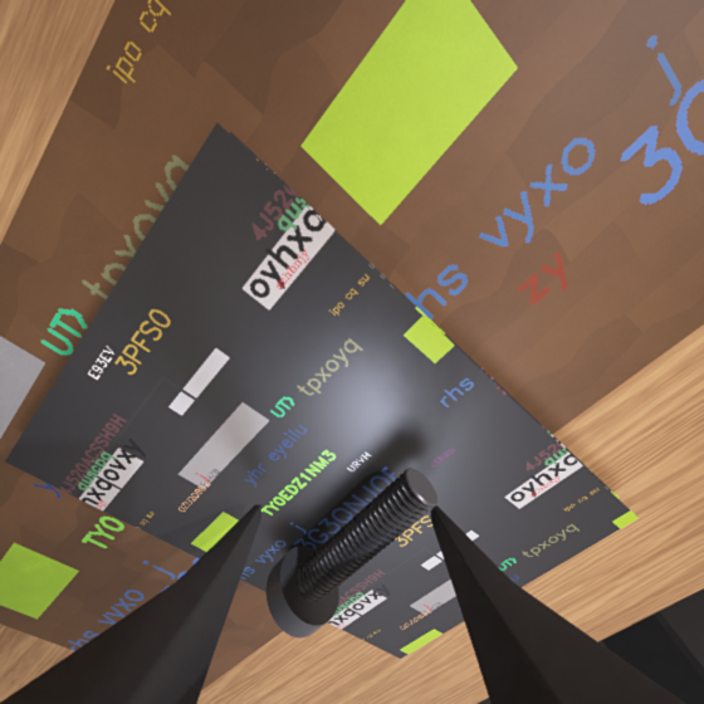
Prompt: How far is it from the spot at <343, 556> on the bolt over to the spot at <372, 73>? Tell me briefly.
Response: Somewhere around 16.1 cm.

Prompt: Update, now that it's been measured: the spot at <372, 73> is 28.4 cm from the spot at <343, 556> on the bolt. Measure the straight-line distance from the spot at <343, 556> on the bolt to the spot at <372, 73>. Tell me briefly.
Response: The stated value is 28.4 cm.

